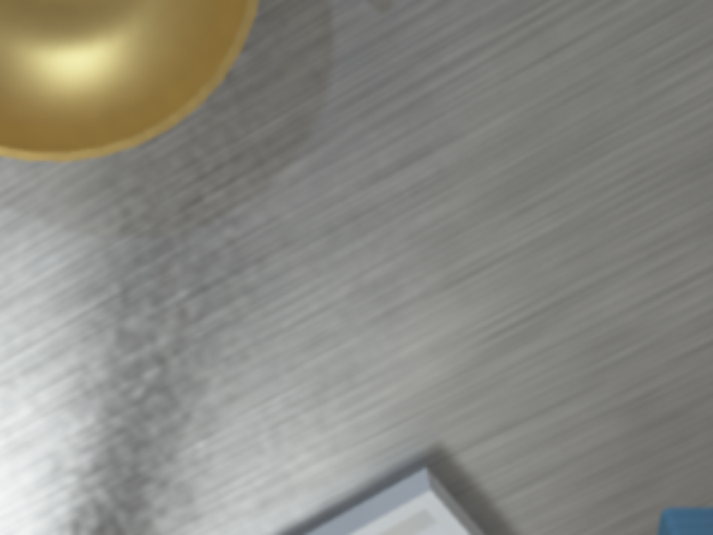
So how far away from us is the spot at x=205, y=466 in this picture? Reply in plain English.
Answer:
The camera is 47.9 cm from the spot at x=205, y=466.
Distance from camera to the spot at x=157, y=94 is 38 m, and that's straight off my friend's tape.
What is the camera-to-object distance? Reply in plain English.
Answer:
Roughly 37.5 cm. The 38 m figure must have the wrong number or unit.
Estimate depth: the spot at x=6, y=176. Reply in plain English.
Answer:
41.1 cm or so.
